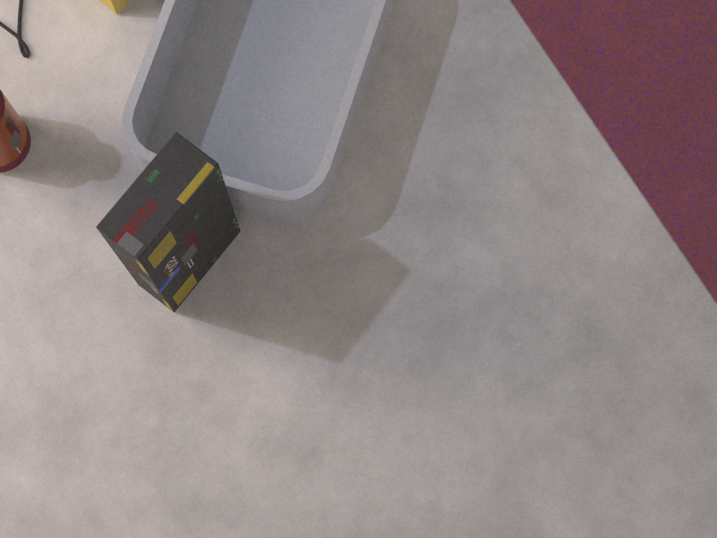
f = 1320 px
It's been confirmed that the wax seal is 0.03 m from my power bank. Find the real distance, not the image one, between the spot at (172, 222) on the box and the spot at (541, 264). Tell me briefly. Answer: I'd say 0.33 m.
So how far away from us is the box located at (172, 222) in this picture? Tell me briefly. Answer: I'd estimate 0.91 m.
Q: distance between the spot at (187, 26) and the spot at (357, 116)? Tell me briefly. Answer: roughly 0.16 m
